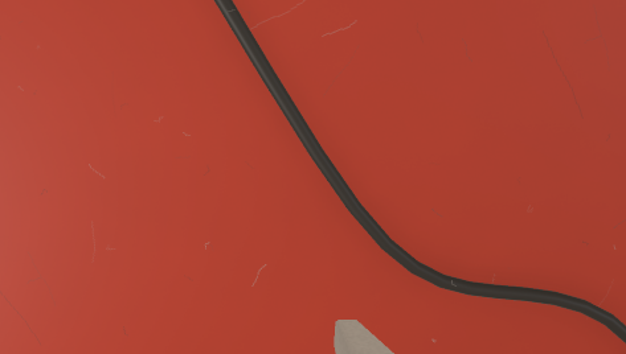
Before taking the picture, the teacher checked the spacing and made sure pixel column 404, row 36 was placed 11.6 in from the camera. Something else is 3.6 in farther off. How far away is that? 15.2 in
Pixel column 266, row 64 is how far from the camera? 11.2 in
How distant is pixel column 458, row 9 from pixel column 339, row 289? 5.2 in
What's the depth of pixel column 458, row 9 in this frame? 11.6 in
